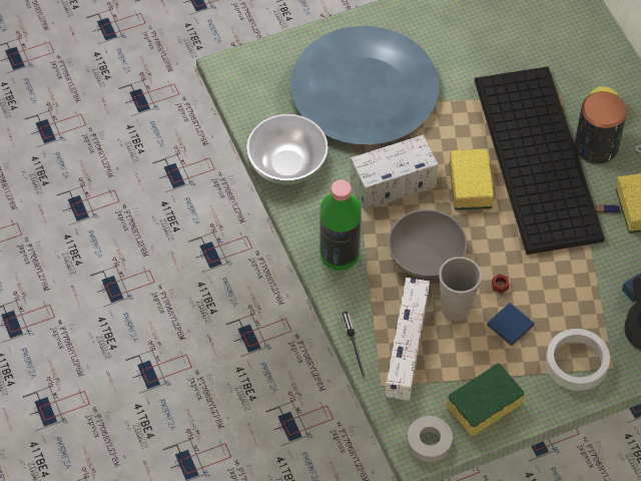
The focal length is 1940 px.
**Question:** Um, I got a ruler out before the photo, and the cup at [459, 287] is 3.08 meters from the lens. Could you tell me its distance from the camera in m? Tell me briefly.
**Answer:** According to the information above, 3.08 meters.

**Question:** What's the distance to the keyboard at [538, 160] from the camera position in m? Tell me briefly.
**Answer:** 3.23 meters.

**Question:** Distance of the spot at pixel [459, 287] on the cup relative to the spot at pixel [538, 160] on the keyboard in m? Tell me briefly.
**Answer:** I get 0.29 meters.

